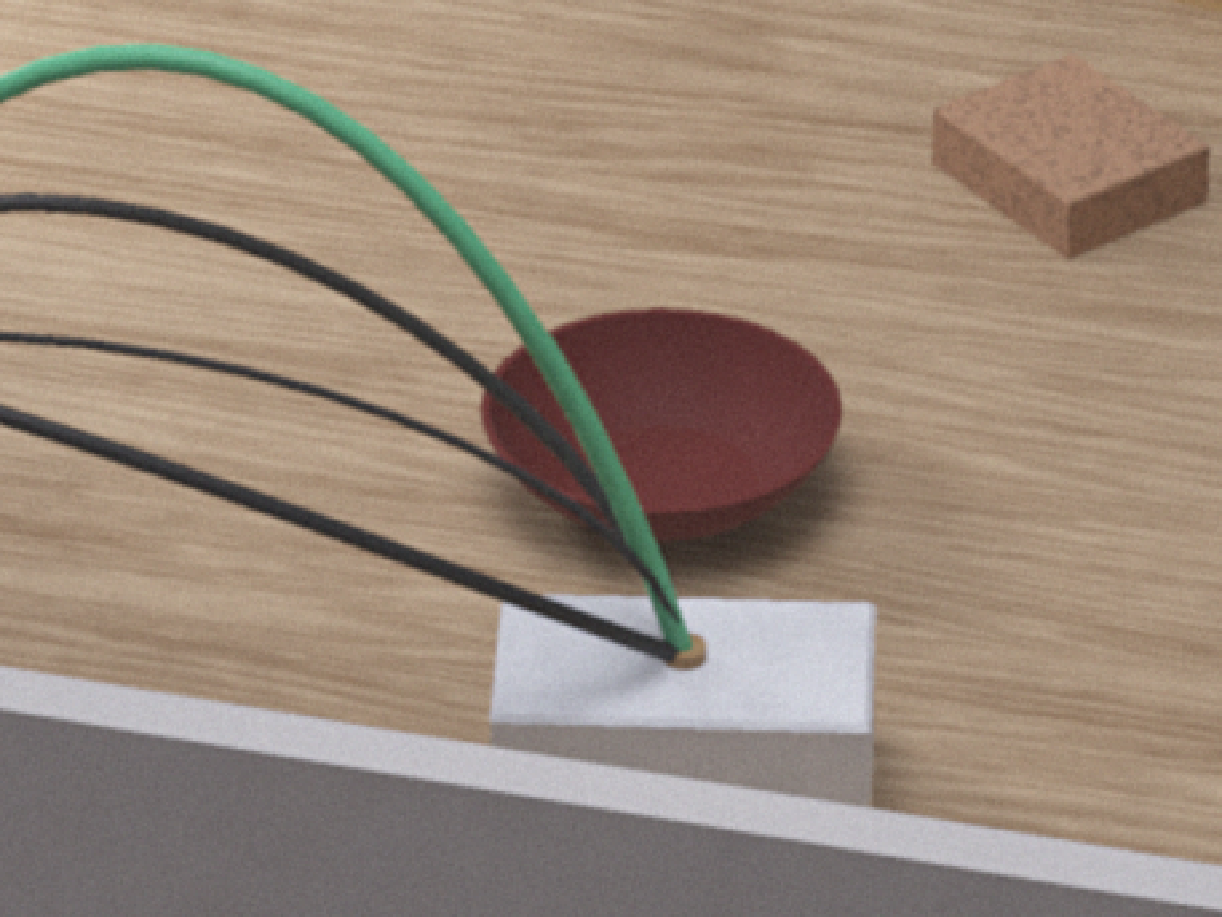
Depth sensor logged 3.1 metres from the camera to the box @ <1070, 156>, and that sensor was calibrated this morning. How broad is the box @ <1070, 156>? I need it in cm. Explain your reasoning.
Distance from the camera = 310.0 cm (given)
Edge pixels: (976, 92), (1161, 219)
Span in pixels = sqrt((1161 - 976)^2 + (219 - 92)^2) = 224 px
Focal length ≈ 9000 px
Physical span = distance from the camera * span in pixels / focal length = 310.0 * 224 / 9000 = 7.7 cm
